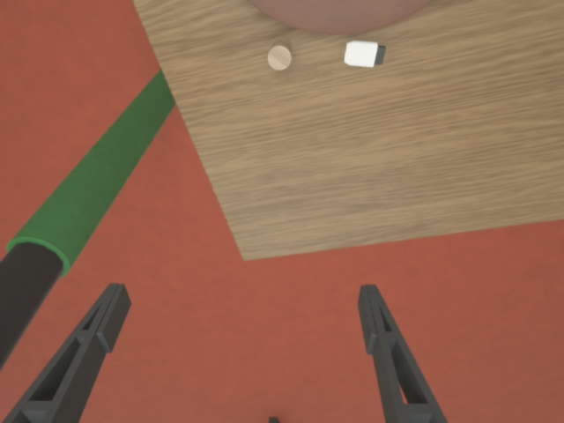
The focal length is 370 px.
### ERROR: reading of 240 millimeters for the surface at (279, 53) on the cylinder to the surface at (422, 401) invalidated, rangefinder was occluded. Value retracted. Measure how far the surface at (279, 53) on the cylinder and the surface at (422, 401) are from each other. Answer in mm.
313 millimeters.

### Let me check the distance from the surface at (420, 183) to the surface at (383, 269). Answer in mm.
1231 millimeters.

